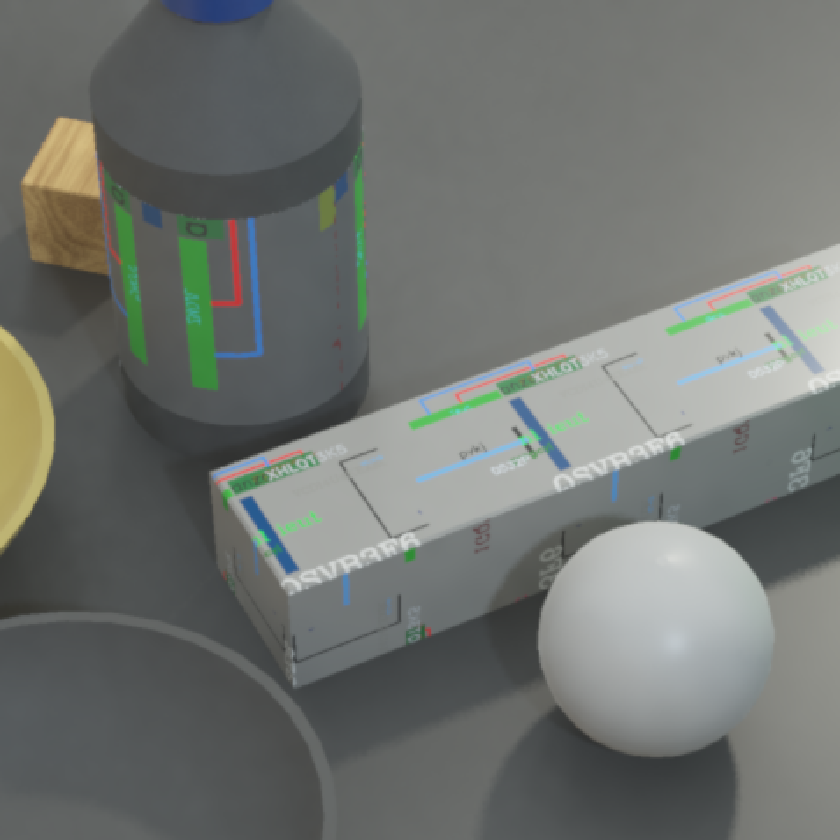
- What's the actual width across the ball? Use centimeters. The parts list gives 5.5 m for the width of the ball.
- I think there's been a mix-up: it looks like 5.5 cm, not 5.5 m.
